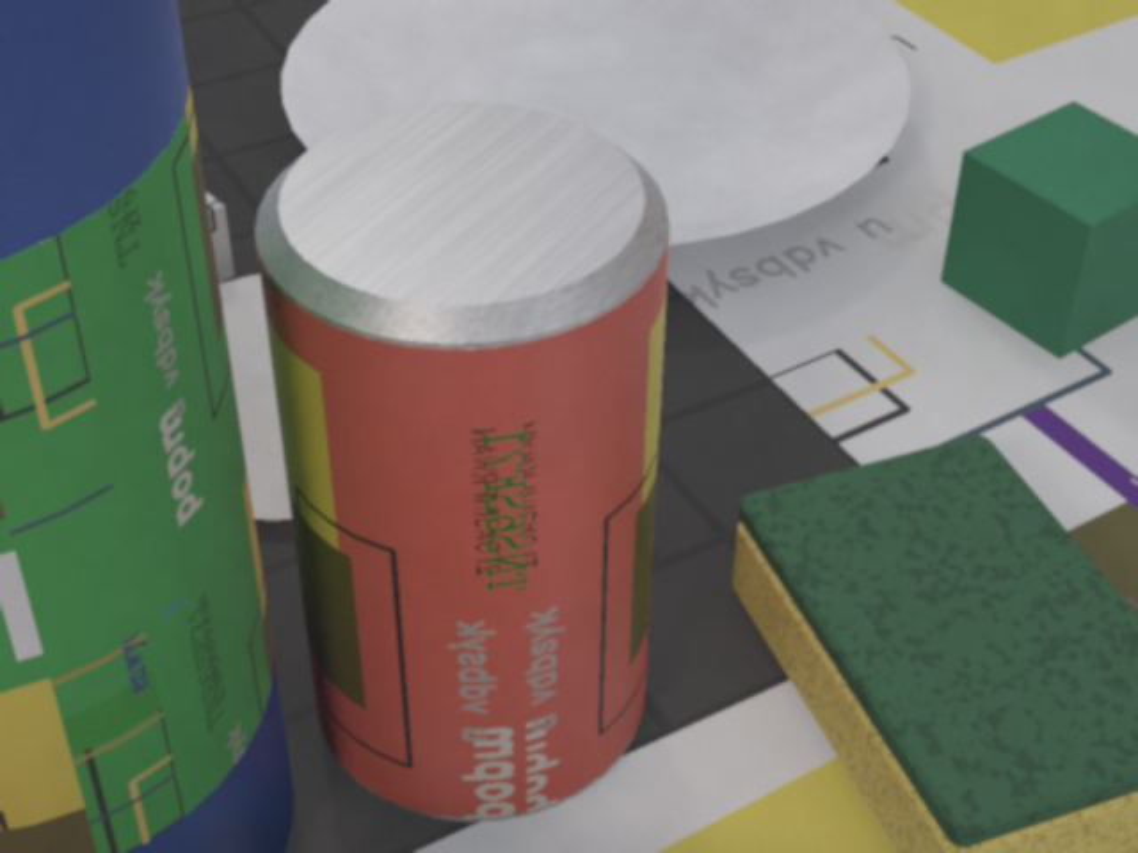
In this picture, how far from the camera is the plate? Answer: The plate sits about 546 millimetres away.
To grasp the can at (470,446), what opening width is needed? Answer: Something like 63 millimetres.
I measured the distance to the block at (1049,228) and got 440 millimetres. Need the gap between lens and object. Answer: 440 millimetres.
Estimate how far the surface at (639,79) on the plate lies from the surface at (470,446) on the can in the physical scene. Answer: I get 297 millimetres.
